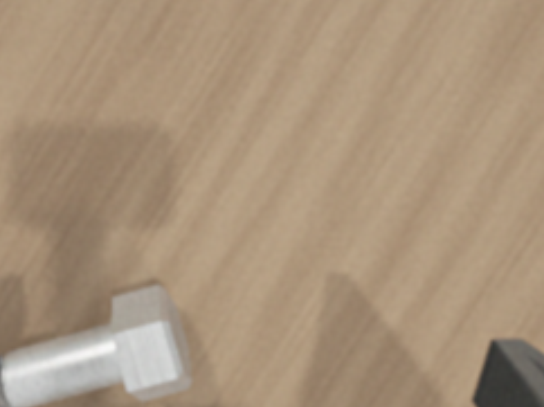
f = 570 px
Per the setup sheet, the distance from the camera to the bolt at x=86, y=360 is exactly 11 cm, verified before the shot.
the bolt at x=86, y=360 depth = 11 cm.
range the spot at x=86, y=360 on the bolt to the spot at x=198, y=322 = 2.8 cm.
